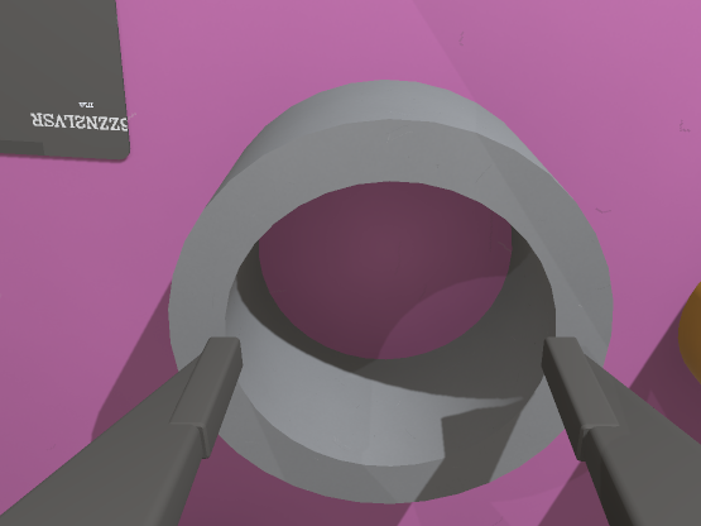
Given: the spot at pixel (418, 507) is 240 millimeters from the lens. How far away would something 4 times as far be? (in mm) 960 millimetres.
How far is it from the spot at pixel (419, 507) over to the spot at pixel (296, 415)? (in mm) 94 millimetres.
